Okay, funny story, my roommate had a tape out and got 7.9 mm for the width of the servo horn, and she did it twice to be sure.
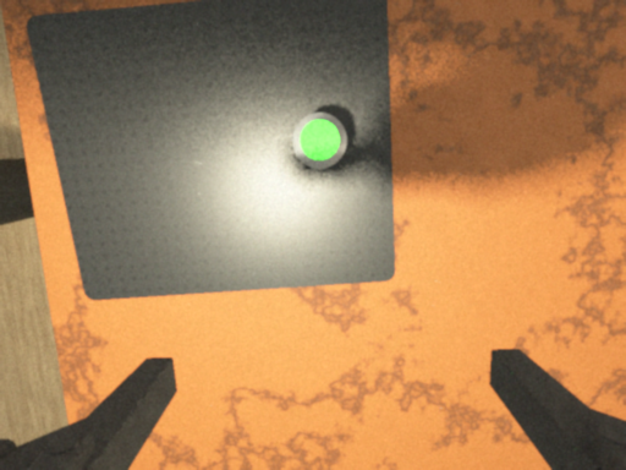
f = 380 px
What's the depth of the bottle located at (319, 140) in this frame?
293 mm
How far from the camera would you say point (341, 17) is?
370 mm
